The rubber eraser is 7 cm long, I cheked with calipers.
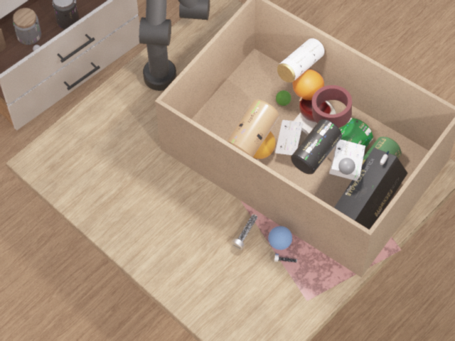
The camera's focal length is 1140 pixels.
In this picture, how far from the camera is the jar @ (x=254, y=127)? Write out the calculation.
Real span ≈ 12.9 cm
Edge pixels: (239, 149), (269, 104)
Span in pixels = √((269 − 239)² + (149 − 104)²) = 54 px
Distance from the camera = focal length × real span / span in pixels = 1140 × 12.9 / 54 = 272.3 cm
